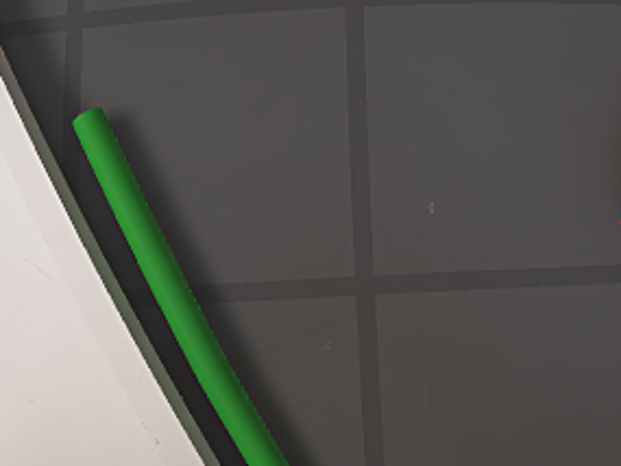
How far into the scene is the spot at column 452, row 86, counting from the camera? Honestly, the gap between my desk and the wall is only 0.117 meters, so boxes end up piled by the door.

0.153 meters

